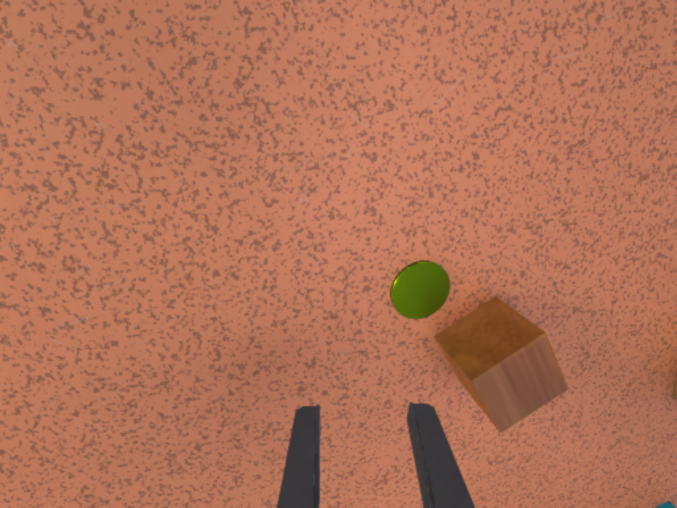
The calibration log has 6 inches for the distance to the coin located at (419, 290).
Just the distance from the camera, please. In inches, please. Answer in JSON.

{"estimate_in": 6}

